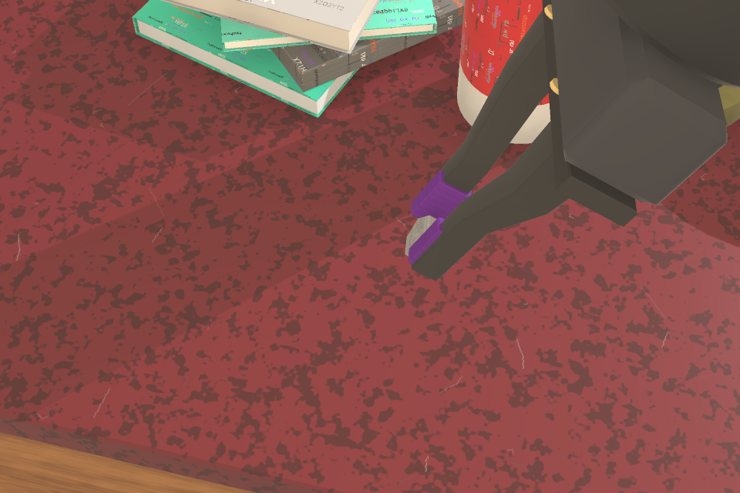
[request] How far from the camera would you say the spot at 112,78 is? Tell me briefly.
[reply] It's roughly 35.2 in from the lens.
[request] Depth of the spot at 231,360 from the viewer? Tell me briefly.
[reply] The depth is 29.7 in.
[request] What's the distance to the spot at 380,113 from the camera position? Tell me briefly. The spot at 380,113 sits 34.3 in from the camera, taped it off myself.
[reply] No need to estimate: it's 34.3 in.
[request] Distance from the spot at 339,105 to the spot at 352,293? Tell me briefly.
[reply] I get 6.4 in.
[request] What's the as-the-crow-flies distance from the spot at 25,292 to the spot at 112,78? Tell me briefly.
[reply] Straight line: 7.6 in.
